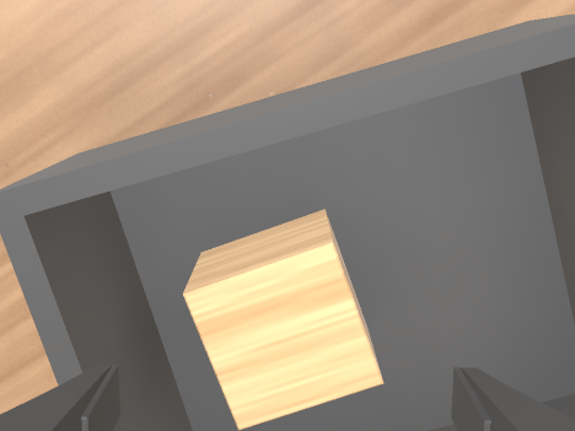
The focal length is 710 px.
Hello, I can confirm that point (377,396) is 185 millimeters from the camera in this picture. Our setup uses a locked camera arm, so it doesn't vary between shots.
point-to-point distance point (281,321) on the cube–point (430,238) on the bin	50 millimeters
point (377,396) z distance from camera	185 millimeters
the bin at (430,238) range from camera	176 millimeters
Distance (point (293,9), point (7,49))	69 millimeters
